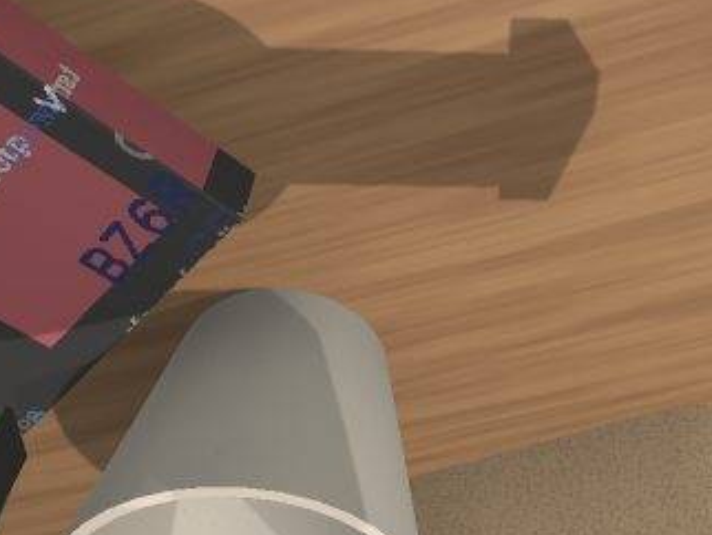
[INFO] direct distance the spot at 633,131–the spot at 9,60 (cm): 14.6
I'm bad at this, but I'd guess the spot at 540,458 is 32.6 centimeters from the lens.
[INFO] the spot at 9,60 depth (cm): 21.1
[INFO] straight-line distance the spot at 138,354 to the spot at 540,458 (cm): 12.7
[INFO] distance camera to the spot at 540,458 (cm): 30.2
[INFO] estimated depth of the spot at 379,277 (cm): 26.9
